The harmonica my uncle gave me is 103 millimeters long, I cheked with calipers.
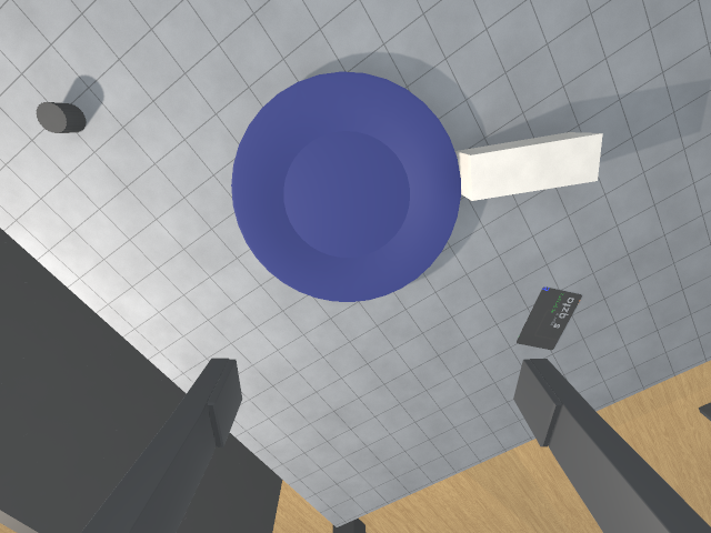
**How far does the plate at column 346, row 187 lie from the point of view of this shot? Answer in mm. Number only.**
371

